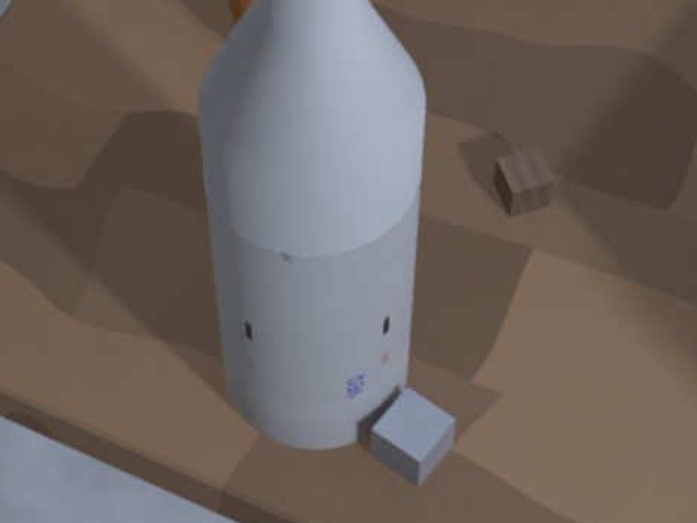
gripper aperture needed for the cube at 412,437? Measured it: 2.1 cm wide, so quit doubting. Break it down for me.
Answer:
True span = 2.1 cm (given)
Answer: 2.1 cm
